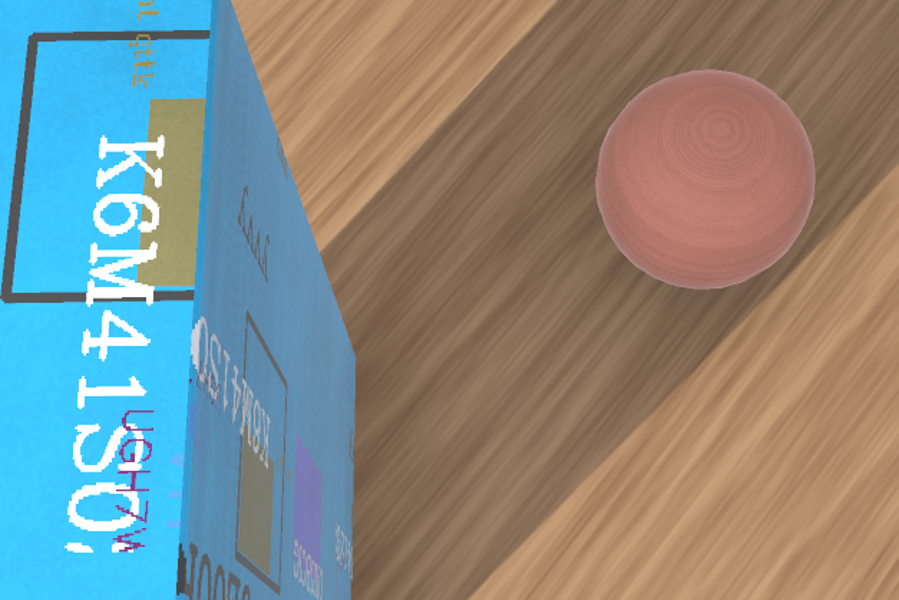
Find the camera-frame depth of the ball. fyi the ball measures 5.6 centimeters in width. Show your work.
Real span = 5.6 cm (from the question)
Opposite edges: (607, 228), (803, 130)
Apparent span = sqrt((803 - 607)^2 + (228 - 130)^2) = 219 px
Focal length ≈ 1310 px
Distance = focal length * real span / apparent span = 1310 * 5.6 / 219 = 33.5 cm
